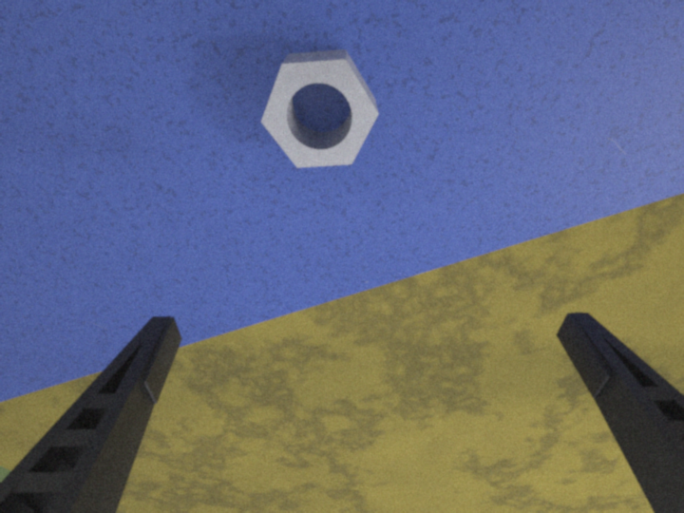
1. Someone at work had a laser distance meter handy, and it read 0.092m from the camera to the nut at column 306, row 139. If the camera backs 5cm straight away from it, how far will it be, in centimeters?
14.2cm
